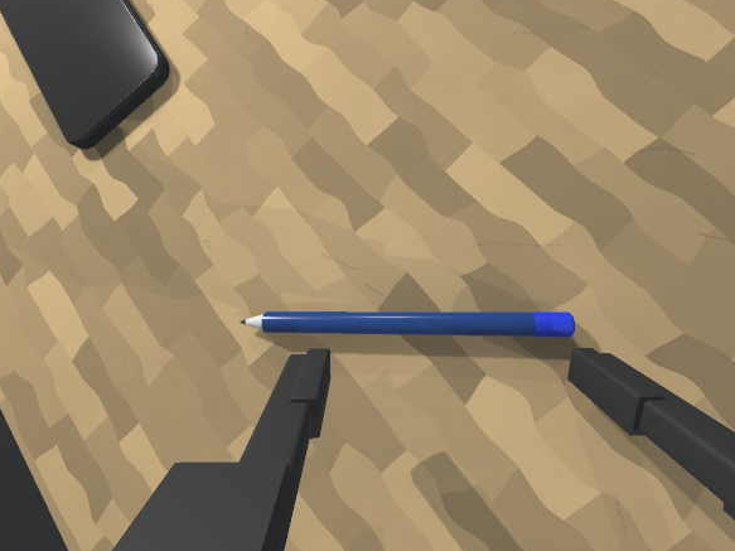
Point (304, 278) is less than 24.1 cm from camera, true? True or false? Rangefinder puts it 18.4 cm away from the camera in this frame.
True

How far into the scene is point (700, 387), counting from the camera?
The depth is 13.8 cm.

